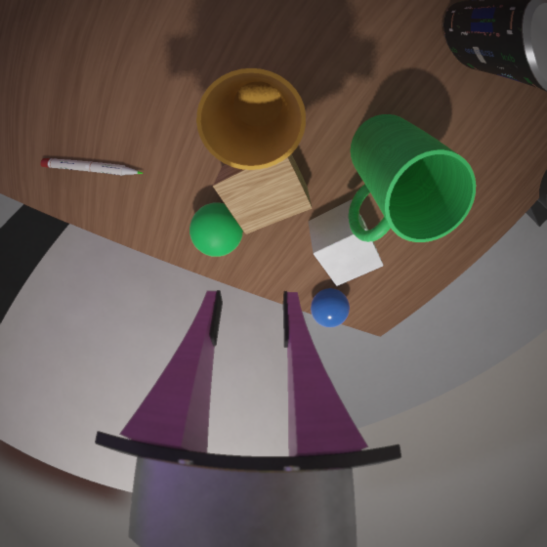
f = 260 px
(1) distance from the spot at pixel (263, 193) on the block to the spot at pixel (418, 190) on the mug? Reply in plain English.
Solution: In the real scene, the spot at pixel (263, 193) on the block and the spot at pixel (418, 190) on the mug are separated by 148 mm, point to point.
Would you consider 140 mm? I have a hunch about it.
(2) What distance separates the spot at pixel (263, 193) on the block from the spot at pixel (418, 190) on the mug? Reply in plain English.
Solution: Taking depth into account, the spot at pixel (263, 193) on the block and the spot at pixel (418, 190) on the mug are 148 mm apart.
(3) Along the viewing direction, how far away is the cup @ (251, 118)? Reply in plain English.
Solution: The depth of the cup @ (251, 118) is 210 mm.
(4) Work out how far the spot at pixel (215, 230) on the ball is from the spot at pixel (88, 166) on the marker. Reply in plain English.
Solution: A string stretched from the spot at pixel (215, 230) on the ball to the spot at pixel (88, 166) on the marker would measure 169 mm.
